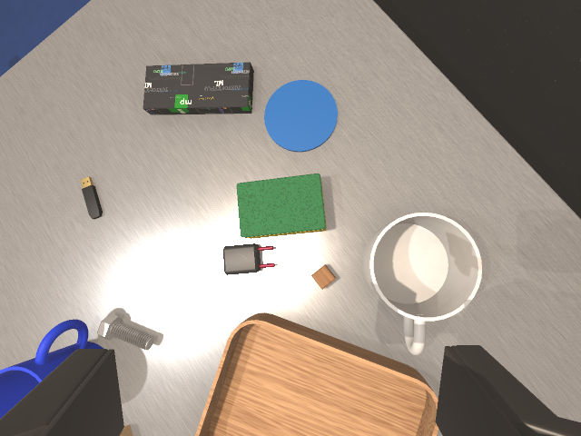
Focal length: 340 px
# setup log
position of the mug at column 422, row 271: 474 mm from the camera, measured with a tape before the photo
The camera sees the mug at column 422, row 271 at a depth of 474 mm.
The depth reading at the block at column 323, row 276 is 472 mm.
